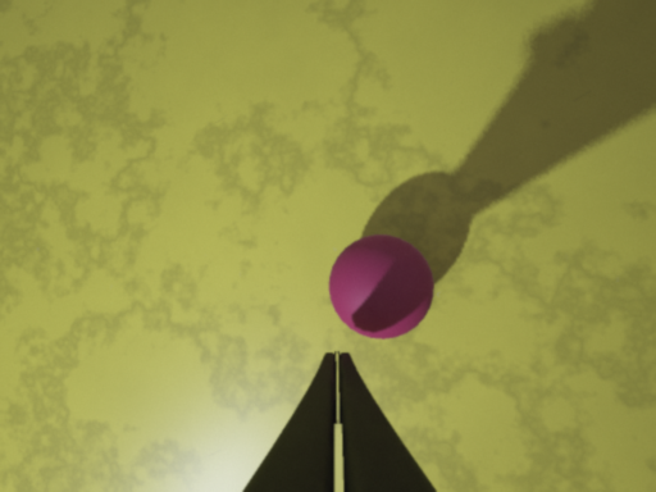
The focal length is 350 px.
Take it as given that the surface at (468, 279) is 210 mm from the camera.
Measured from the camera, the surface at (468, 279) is 210 mm away.
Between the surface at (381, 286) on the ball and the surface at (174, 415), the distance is 180 mm.
